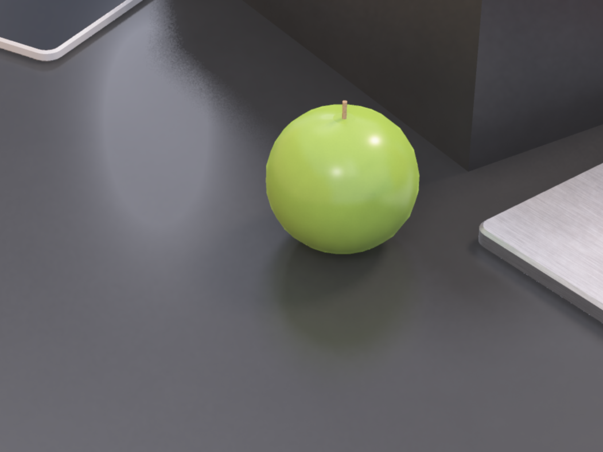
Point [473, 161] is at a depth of 1050 mm.
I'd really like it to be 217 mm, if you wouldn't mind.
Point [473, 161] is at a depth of 1050 mm.
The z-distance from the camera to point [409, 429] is 859 mm.
